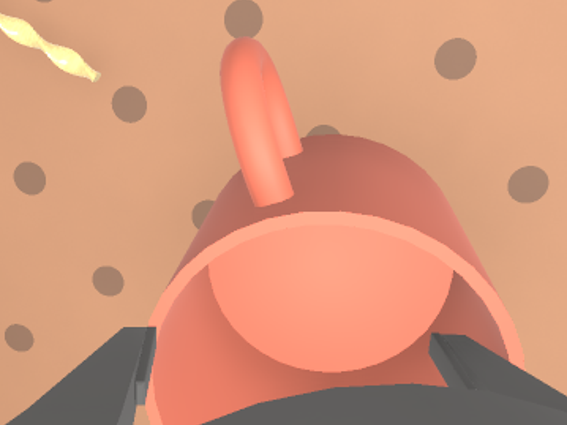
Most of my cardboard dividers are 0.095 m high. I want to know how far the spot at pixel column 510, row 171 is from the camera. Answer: about 0.232 m
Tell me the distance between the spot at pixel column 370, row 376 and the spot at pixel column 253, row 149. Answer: about 0.118 m
